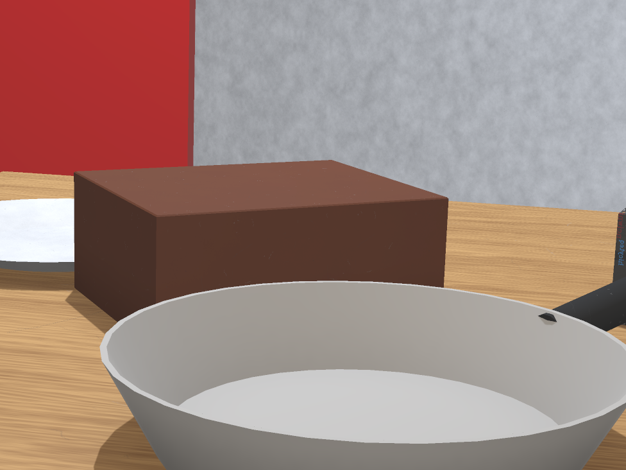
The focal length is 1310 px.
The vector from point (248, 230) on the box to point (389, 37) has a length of 3581 mm.
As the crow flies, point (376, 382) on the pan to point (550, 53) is 3250 mm.
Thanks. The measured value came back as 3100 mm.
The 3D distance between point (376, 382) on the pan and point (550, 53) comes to 3100 mm.
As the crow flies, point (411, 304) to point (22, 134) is 1776 mm.
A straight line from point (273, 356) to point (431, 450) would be 205 mm long.
